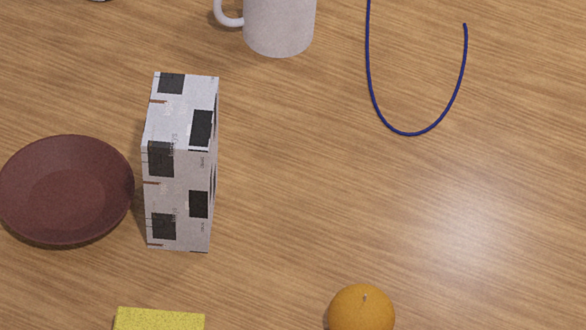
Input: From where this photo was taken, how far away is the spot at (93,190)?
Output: In camera coordinates, the spot at (93,190) has a depth of 1256 millimetres.
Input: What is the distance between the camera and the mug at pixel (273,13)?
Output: The camera is separated from the mug at pixel (273,13) by 1342 millimetres.
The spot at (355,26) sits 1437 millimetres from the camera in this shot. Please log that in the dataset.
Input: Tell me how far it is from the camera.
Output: Seen from the camera, the spot at (355,26) lies at a depth of 1437 millimetres.
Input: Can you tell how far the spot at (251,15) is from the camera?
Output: Seen from the camera, the spot at (251,15) lies at a depth of 1363 millimetres.
